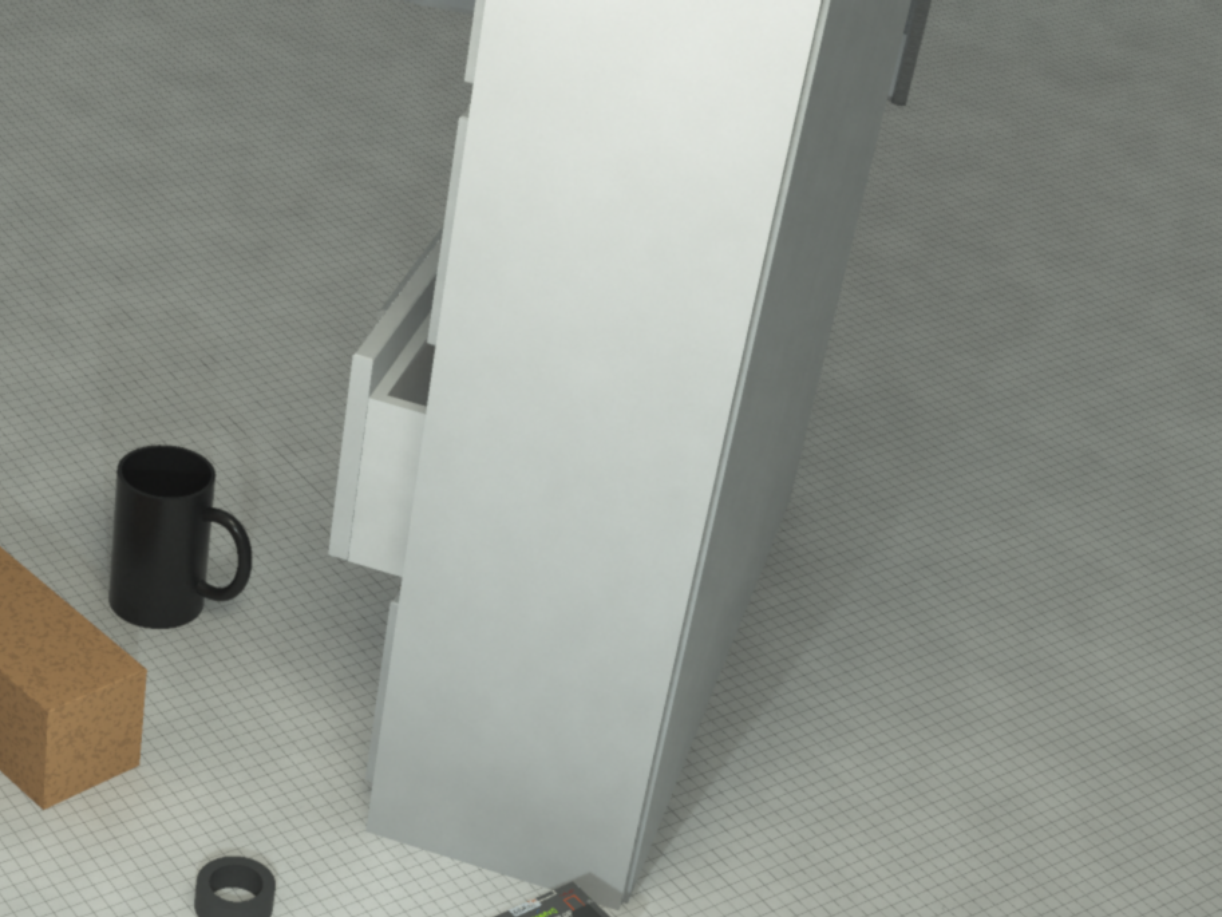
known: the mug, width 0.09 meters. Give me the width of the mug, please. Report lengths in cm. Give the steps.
Real size = 9.0 cm (from the question)
So the width is 9.0 cm.
